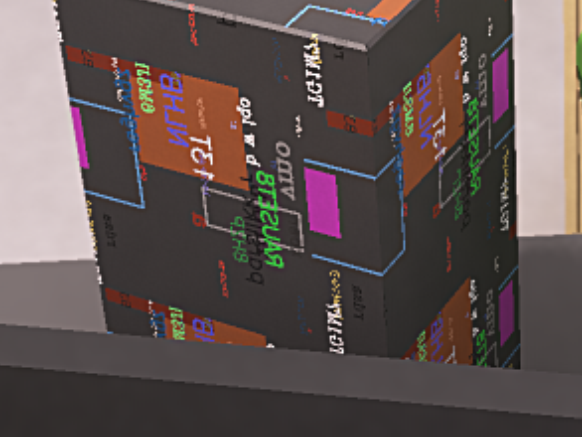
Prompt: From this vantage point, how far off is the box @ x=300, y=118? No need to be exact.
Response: 0.4 m

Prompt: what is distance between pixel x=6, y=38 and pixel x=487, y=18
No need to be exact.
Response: 1.97 m

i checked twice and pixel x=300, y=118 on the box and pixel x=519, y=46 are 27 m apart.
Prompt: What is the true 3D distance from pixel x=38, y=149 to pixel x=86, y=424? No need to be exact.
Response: 1.76 m

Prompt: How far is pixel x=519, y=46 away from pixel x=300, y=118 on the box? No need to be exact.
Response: 27 m can't be right. It looks like about 1.88 m.

